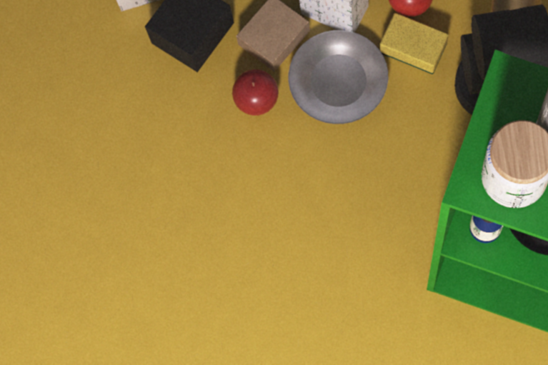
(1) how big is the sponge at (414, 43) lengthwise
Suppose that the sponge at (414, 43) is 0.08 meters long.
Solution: 0.08 meters
